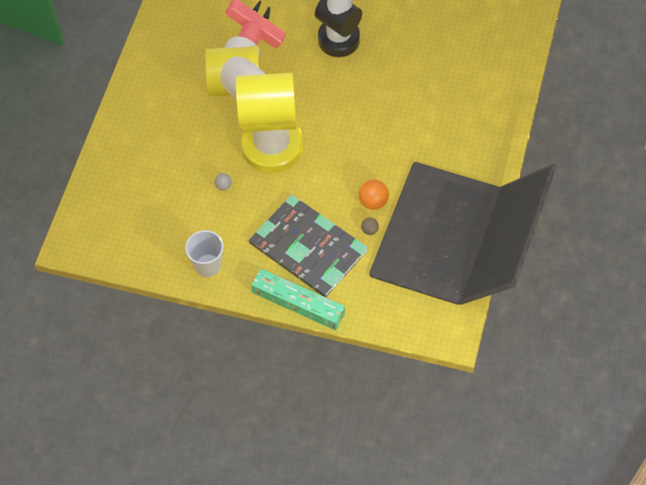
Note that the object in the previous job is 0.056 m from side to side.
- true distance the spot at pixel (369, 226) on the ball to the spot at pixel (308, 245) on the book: 0.14 m
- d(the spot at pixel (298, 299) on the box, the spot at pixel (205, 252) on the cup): 0.25 m
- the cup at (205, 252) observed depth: 3.23 m
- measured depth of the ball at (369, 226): 3.22 m
